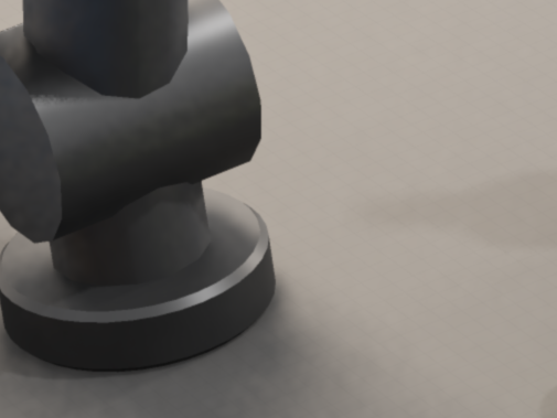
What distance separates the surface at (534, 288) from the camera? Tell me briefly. The surface at (534, 288) sits 2.66 m from the camera.
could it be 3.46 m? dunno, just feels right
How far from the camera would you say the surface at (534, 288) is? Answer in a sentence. The z-distance from the camera to the surface at (534, 288) is 2.66 m.
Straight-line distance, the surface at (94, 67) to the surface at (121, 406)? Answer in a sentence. Measured in 3D, the distance from the surface at (94, 67) to the surface at (121, 406) is 0.17 m.
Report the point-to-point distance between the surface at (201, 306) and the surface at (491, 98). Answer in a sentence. The direct distance between the surface at (201, 306) and the surface at (491, 98) works out to 0.29 m.
